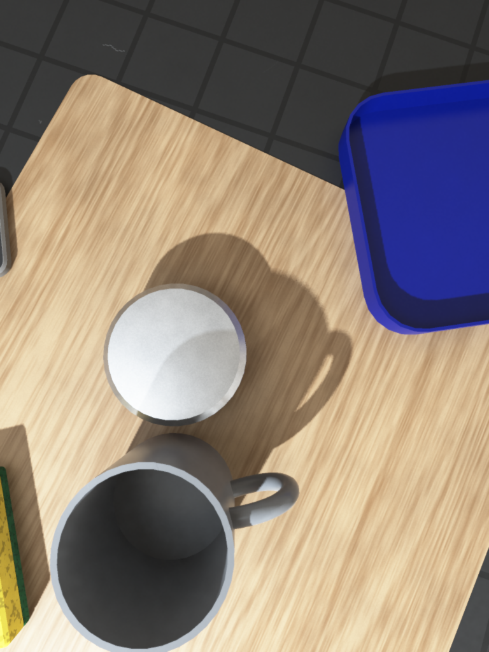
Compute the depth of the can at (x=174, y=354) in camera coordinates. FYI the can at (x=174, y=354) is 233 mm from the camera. 233 mm
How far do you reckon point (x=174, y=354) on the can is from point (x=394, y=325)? 141 mm
